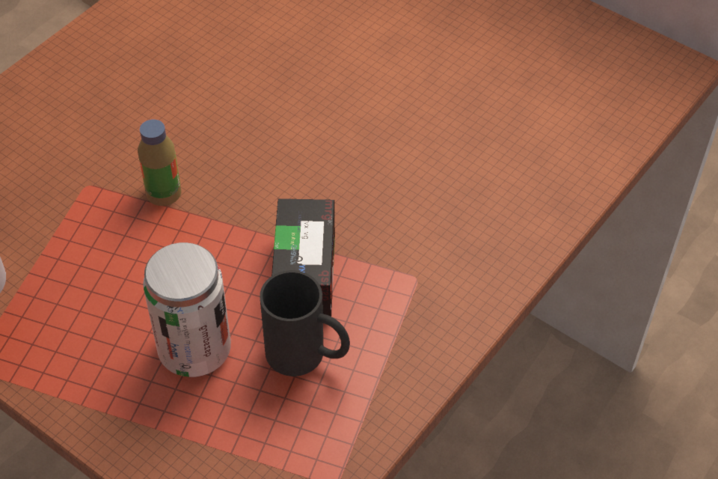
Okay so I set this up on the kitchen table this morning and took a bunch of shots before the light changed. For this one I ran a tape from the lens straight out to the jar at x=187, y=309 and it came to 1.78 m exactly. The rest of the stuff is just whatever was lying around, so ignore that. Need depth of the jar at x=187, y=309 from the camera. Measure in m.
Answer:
1.78 m
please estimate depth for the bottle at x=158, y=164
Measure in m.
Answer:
2.05 m
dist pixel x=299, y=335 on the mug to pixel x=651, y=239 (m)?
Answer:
1.25 m
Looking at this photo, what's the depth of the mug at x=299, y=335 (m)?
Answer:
1.84 m
